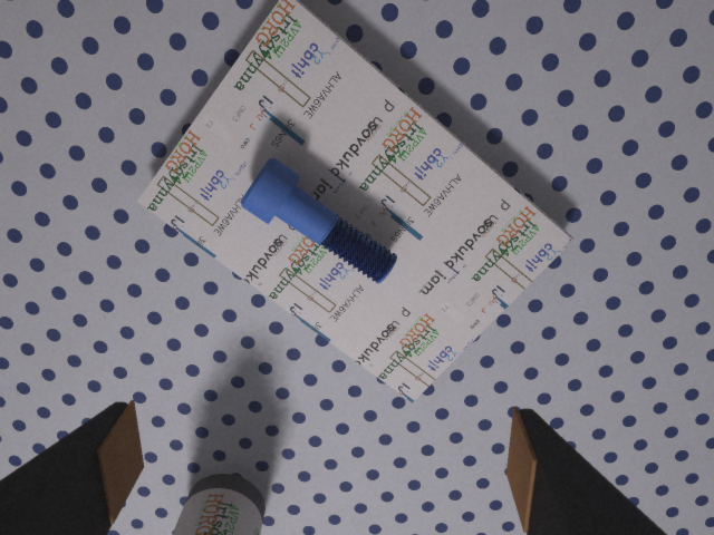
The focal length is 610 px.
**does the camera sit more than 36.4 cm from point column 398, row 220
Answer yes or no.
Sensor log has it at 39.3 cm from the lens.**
Yes.

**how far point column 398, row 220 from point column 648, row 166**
16.9 cm.

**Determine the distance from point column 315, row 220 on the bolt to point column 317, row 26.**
11.3 cm.

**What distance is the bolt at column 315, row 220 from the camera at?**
36.4 cm.

